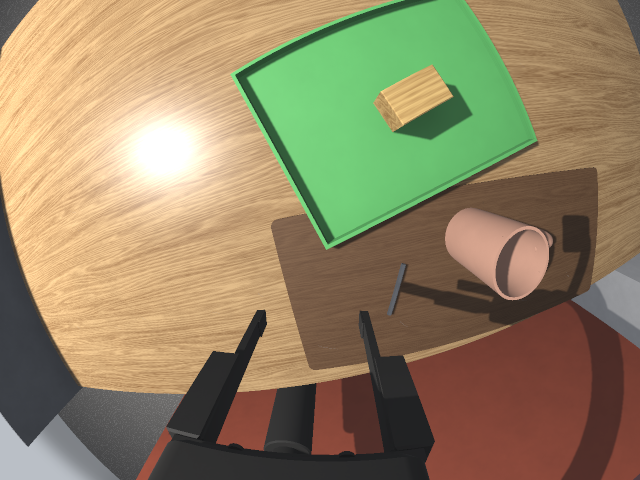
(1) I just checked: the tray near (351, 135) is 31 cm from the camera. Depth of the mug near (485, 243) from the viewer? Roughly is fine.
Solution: Approximately 24 cm
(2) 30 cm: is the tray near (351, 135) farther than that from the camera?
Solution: Yes
